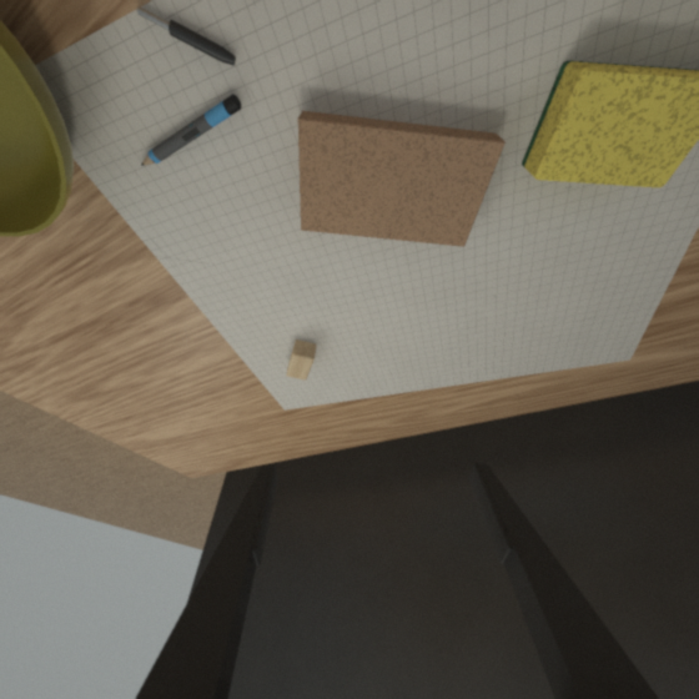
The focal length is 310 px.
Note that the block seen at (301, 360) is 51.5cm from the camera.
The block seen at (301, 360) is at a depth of 51.5cm.
